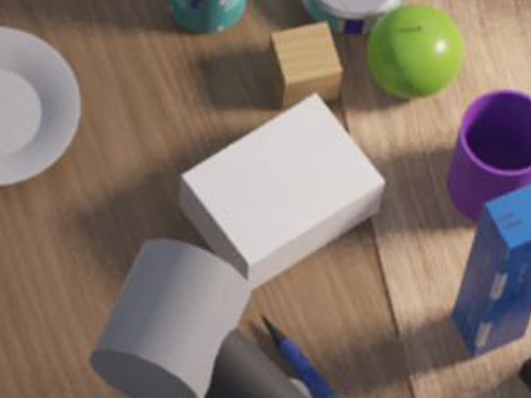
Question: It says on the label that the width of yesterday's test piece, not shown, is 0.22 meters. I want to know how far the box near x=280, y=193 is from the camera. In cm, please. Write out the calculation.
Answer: Real size: about 14.1 cm
Edge pixels: (206, 239), (356, 145)
Size in the image = sqrt((356 - 206)^2 + (239 - 145)^2) = 177 px
Focal length: about 2960 px
Distance = focal length * real size / size in the image = 2960 * 14.1 / 177 = 235.8 cm
